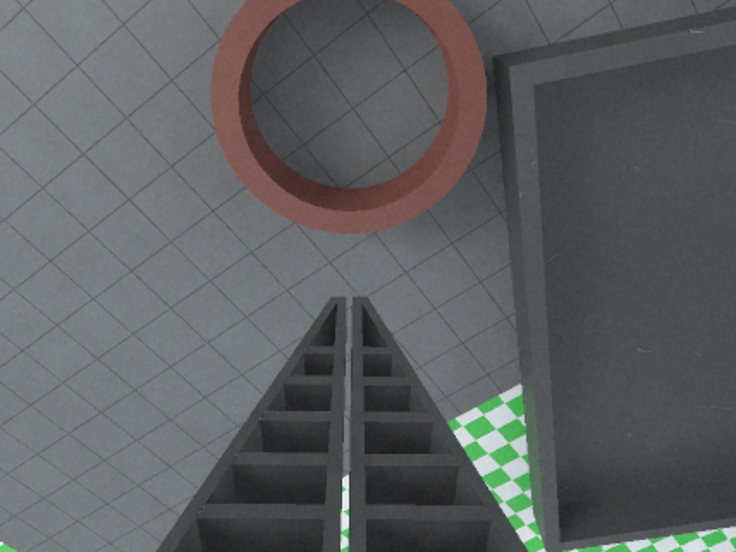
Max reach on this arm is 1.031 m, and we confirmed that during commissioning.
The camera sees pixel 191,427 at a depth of 0.287 m.
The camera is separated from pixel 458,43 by 0.171 m.
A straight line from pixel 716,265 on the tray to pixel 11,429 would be 0.352 m long.
